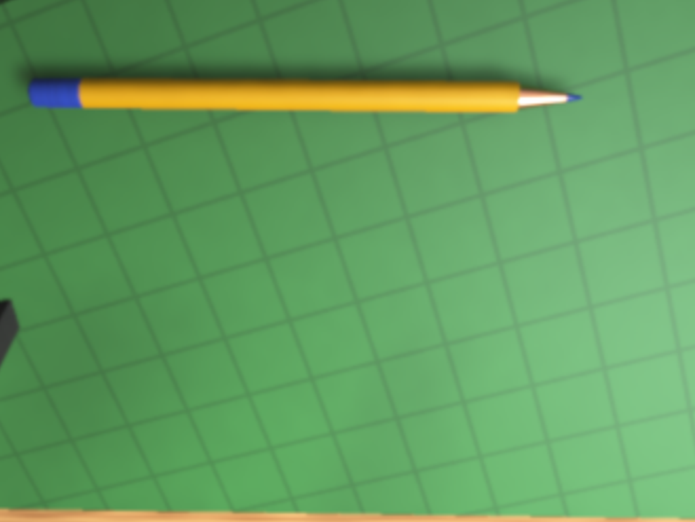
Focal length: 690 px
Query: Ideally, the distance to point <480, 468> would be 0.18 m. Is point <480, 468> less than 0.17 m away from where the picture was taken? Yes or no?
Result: no
